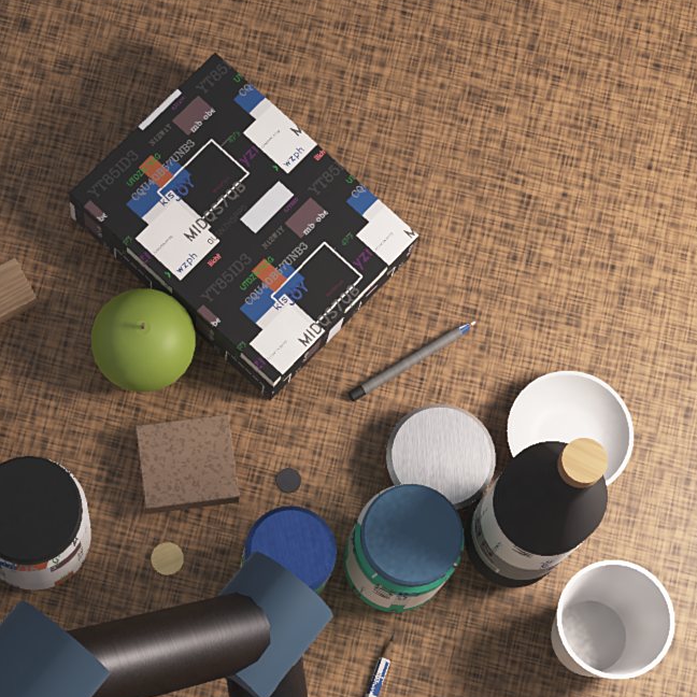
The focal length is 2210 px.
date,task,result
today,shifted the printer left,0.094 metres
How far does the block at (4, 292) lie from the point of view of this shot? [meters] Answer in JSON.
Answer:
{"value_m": 1.73}
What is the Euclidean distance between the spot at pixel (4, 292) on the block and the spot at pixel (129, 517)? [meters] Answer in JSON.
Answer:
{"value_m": 0.2}
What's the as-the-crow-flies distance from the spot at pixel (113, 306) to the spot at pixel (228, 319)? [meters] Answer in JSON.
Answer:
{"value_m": 0.09}
